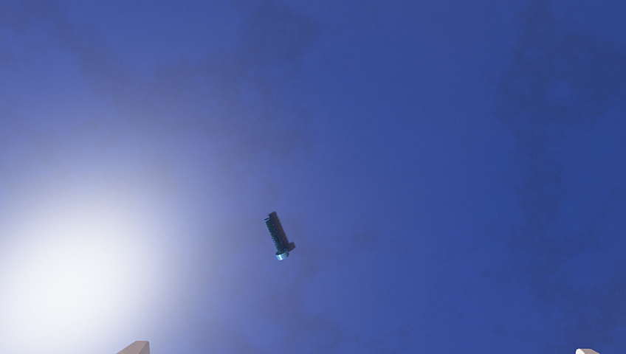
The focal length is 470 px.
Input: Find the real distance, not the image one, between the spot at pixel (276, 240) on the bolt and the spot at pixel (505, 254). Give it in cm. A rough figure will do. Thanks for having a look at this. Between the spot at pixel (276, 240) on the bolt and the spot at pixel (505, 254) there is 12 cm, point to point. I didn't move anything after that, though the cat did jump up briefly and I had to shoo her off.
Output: 12 cm
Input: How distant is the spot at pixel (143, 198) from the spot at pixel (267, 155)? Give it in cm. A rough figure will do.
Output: 7 cm
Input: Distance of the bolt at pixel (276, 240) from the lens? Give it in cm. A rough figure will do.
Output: 24 cm
